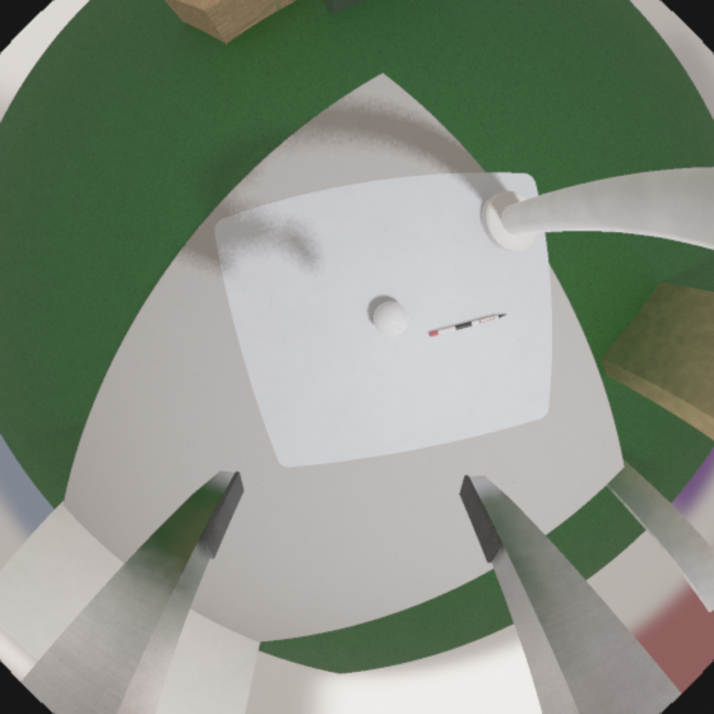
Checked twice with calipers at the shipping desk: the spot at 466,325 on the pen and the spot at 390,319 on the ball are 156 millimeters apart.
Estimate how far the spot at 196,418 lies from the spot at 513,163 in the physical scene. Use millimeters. 1950 millimeters
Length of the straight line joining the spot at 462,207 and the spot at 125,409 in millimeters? 901 millimeters
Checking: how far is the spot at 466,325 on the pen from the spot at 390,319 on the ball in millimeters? 156 millimeters
